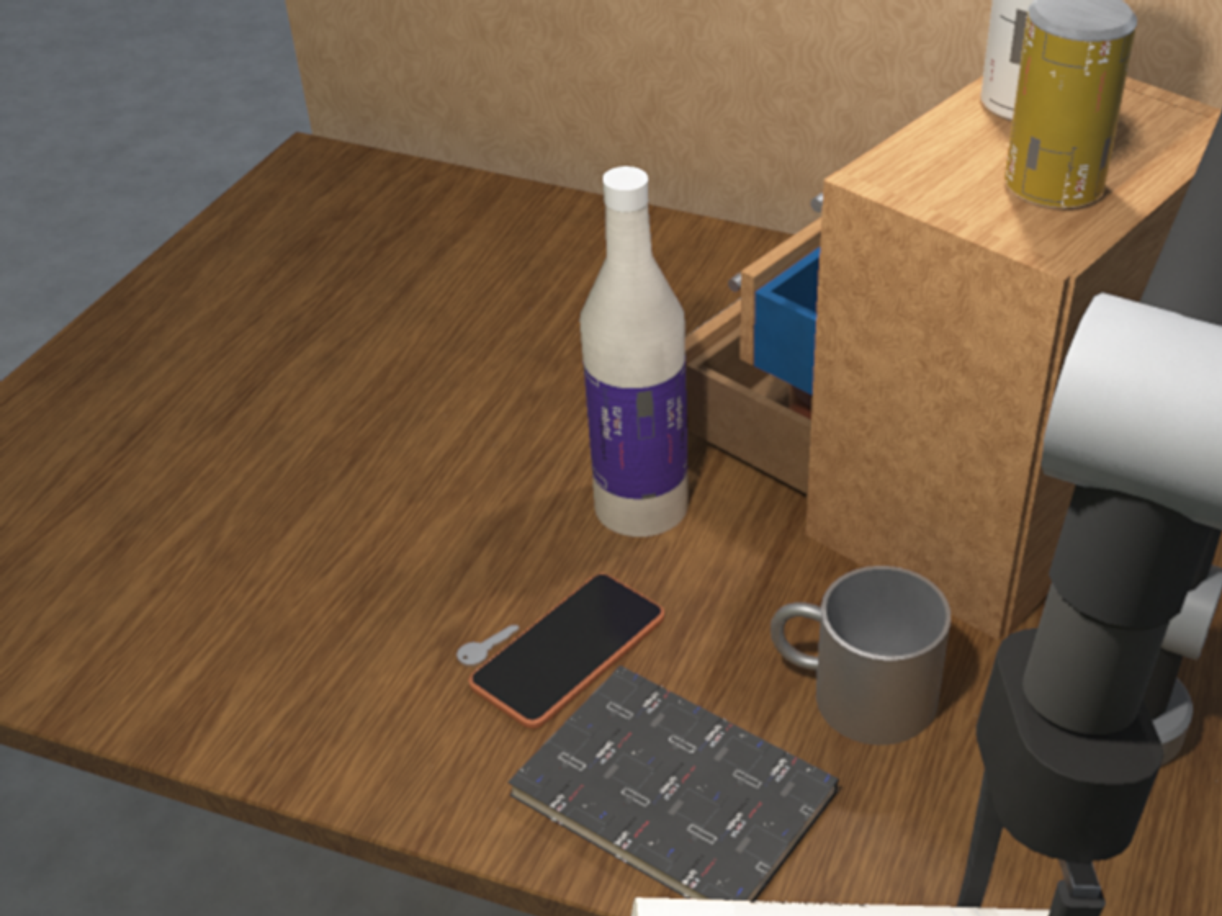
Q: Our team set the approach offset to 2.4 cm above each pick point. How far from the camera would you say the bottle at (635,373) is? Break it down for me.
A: Real span: about 7.4 cm
Edge pixels: (582, 354), (683, 348)
Span in pixels = sqrt((683 - 582)^2 + (354 - 348)^2) = 101 px
Focal length: about 1520 px
Distance = focal length * real span / span in pixels = 1520 * 7.4 / 101 = 111.4 cm
